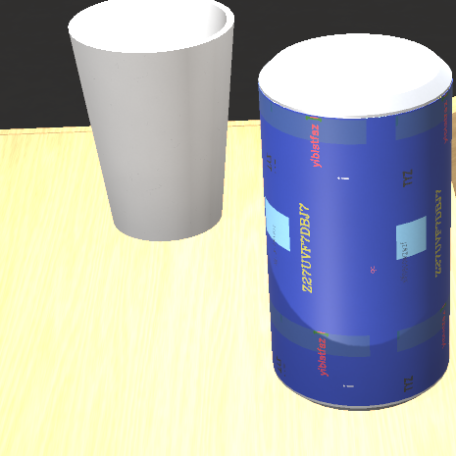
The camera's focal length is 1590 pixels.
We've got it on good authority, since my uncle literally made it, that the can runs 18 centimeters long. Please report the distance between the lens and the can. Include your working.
Real size: about 18.0 cm (given)
Endpoints: (354, 33), (354, 410)
Size in the image = 410 - 33 = 377 px
Depth = focal length * real size / size in the image = 1590 * 18.0 / 377 = 75.9 cm
